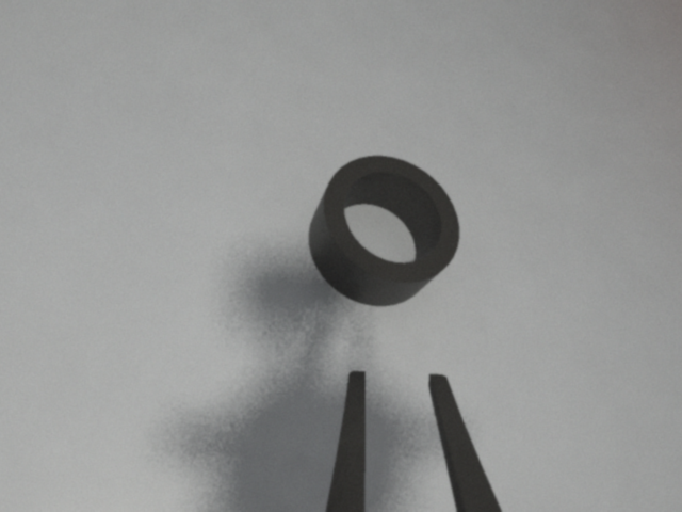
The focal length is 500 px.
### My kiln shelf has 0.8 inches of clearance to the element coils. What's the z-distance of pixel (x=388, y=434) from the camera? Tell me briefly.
It's roughly 13.6 inches from the lens.

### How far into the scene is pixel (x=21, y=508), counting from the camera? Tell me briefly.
Depth: 10.8 inches.

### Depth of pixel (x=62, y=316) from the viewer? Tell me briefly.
Around 12.6 inches.

